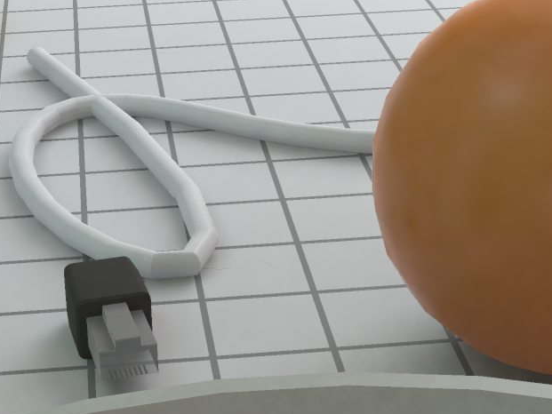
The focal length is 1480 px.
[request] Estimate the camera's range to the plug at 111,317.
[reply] around 296 millimetres
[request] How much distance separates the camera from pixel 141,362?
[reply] around 292 millimetres
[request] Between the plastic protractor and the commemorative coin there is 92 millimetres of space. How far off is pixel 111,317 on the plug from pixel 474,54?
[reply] around 89 millimetres
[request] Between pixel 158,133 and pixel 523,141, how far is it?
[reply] around 177 millimetres
